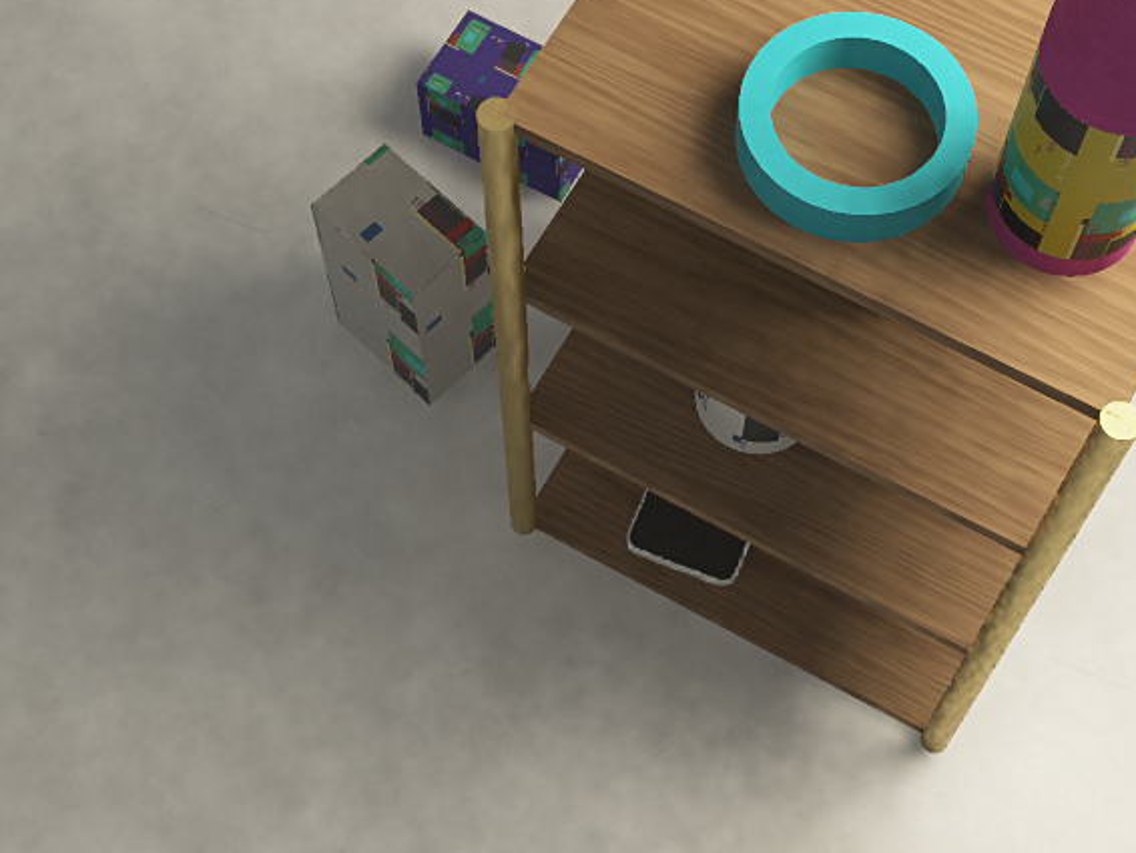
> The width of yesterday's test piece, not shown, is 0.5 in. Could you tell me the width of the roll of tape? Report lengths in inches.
4
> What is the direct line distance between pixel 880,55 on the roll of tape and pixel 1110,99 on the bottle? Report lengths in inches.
6.6
